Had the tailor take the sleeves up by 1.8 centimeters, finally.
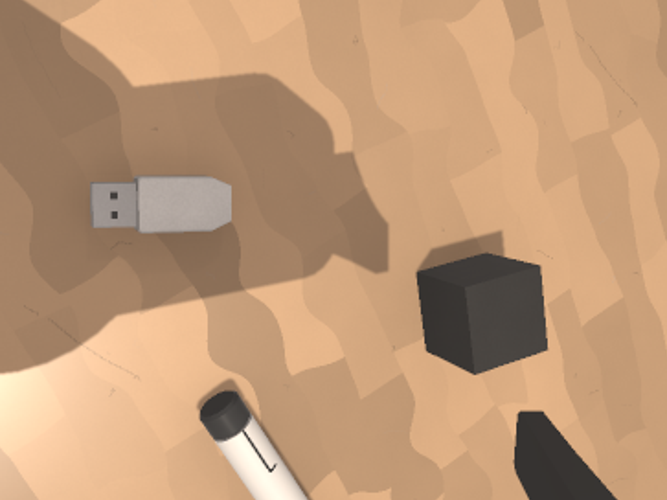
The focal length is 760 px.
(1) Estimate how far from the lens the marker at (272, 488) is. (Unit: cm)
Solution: 22.7 centimetres
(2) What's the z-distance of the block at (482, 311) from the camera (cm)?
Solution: 23.3 centimetres
